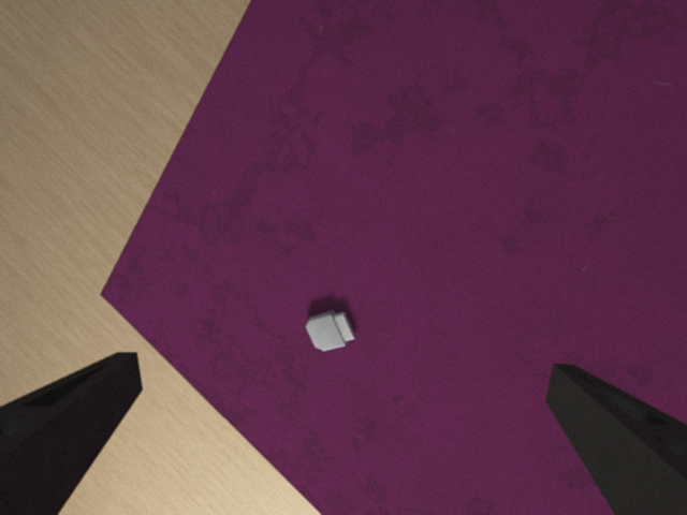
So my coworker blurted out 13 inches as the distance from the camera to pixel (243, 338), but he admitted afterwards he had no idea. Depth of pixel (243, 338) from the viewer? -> ~13.6 inches.
